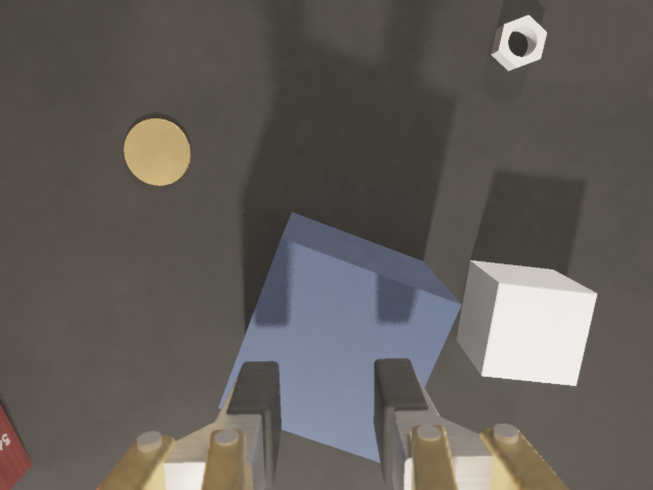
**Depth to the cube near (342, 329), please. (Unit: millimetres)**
154

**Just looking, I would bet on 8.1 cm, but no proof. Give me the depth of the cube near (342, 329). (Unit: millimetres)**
154

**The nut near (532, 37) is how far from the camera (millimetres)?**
189

